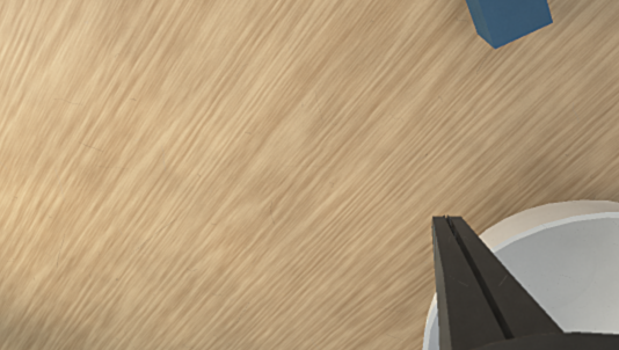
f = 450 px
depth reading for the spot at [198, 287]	0.33 meters
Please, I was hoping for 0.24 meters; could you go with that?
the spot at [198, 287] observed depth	0.33 meters
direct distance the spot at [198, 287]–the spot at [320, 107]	0.16 meters
